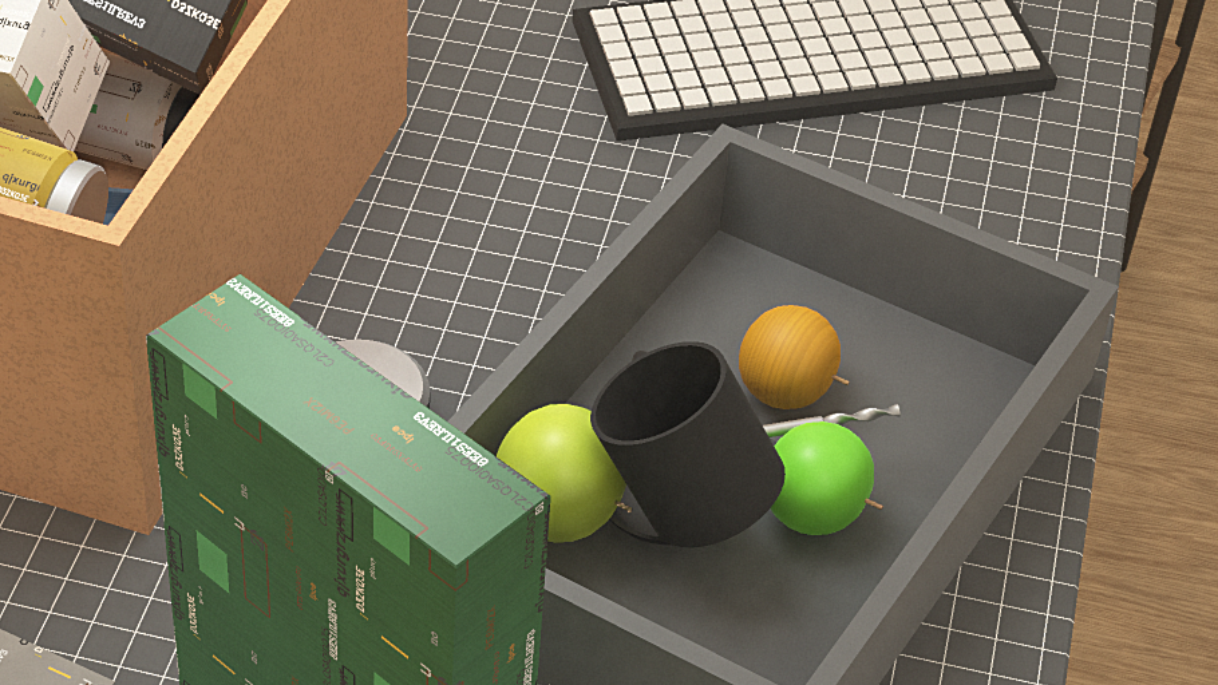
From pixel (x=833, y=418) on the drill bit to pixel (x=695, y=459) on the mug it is 15 cm.
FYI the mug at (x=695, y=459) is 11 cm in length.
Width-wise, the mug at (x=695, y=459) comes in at 7 cm.
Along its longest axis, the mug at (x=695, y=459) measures 11 cm.
